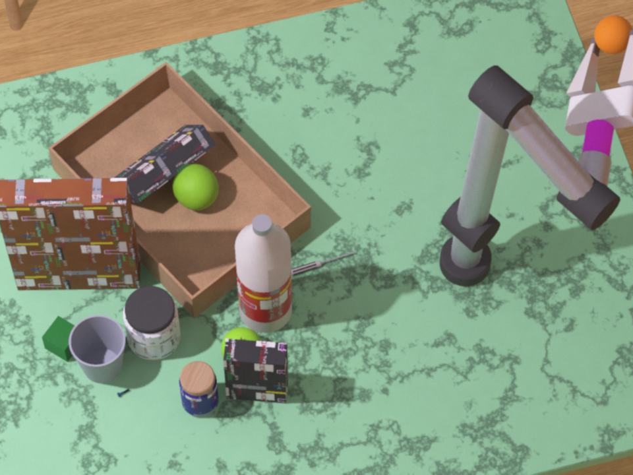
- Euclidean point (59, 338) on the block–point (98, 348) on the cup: 0.07 metres
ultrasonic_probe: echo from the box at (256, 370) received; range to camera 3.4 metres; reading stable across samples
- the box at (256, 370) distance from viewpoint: 3.4 metres
